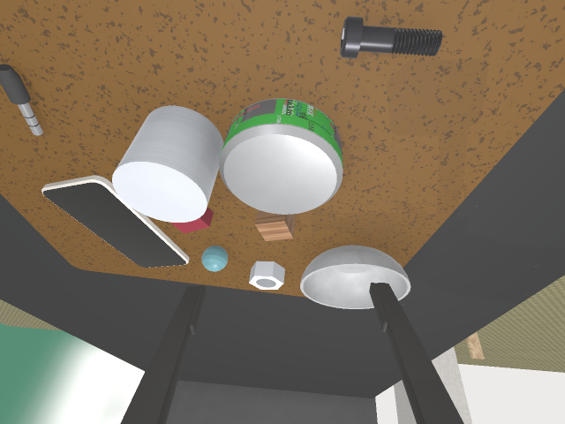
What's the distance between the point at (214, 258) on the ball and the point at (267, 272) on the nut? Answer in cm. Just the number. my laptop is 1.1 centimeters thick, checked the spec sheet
6.7
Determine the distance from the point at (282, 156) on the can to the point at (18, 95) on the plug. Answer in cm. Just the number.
18
